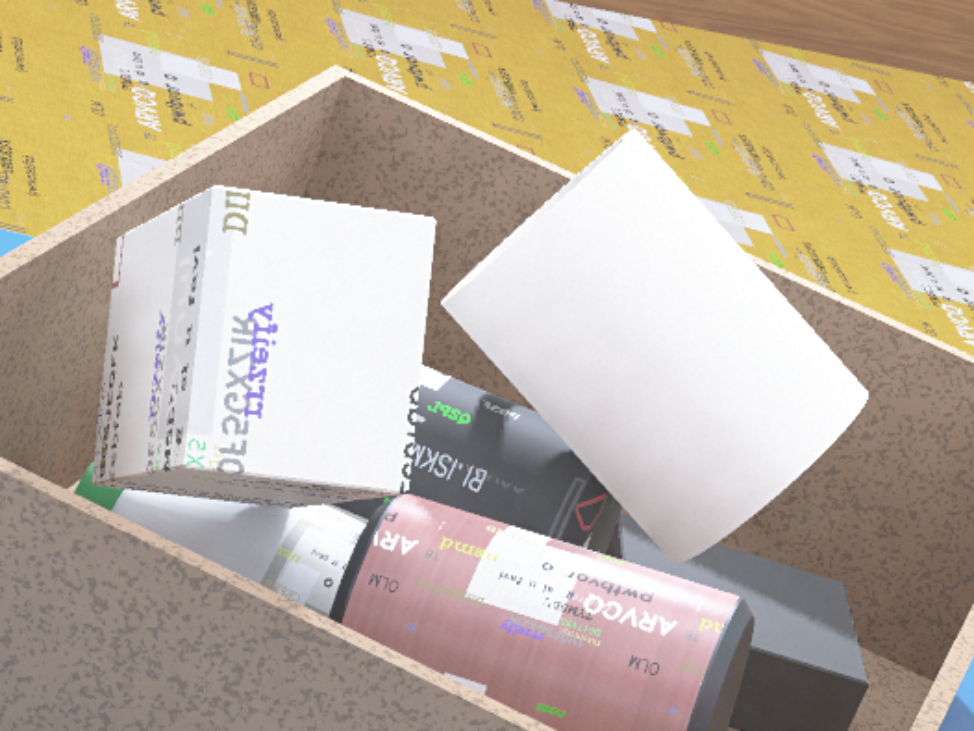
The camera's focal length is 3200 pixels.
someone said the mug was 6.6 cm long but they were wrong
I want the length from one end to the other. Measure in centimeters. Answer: 11.1
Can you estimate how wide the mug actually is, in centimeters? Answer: 7.8
